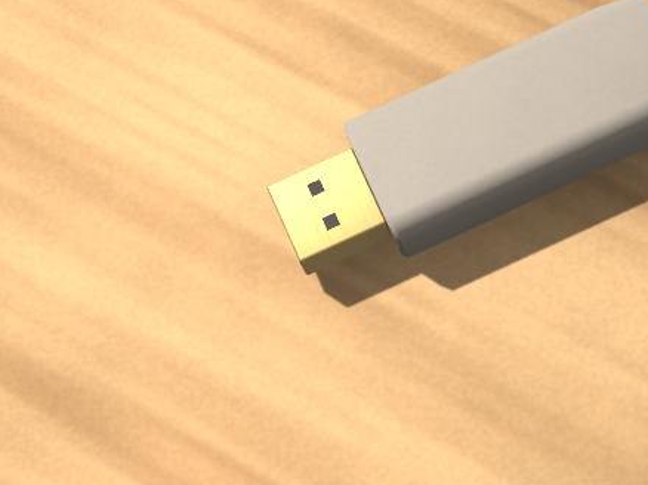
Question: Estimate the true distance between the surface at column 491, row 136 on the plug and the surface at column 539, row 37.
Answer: around 1.5 cm

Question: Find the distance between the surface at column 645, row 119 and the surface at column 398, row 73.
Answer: around 3.7 cm

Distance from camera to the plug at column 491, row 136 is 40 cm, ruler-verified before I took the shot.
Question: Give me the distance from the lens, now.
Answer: 40 cm

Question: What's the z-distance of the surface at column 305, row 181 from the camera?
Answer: around 40.6 cm

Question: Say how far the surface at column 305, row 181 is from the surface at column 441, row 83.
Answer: around 2.1 cm

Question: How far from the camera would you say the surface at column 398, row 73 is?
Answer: around 41.7 cm

